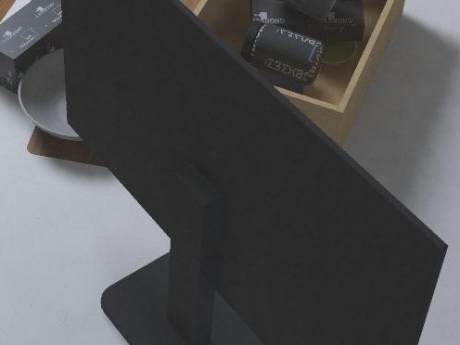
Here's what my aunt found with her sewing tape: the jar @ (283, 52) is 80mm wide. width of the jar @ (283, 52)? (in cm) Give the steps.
Physical size = 8.0 cm (as stated)
There's nothing to calculate: the width is 8.0 cm.
